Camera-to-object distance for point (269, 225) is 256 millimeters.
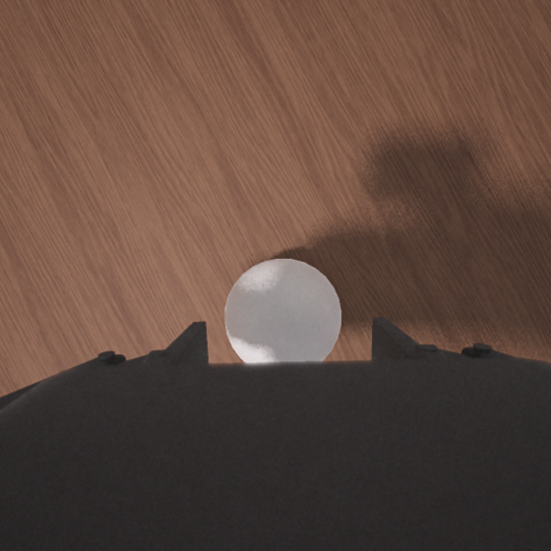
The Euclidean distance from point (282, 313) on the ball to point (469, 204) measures 182 millimeters.
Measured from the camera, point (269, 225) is 256 millimeters away.
